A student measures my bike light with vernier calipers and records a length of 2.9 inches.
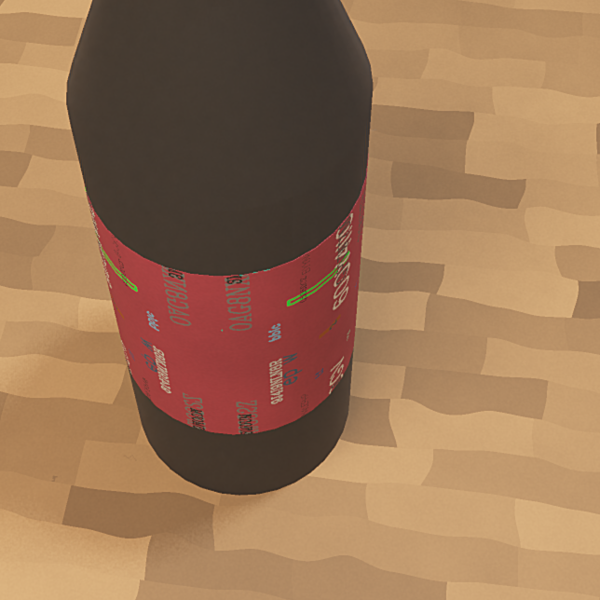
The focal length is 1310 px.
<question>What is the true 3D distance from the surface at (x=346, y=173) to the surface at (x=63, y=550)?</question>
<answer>Somewhere around 6 inches.</answer>
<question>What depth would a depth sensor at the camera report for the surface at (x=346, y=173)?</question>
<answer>Looks like 9.9 inches.</answer>
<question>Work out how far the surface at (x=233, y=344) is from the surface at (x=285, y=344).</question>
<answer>approx 0.5 inches</answer>
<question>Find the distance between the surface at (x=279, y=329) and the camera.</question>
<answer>The surface at (x=279, y=329) sits about 11.1 inches away.</answer>
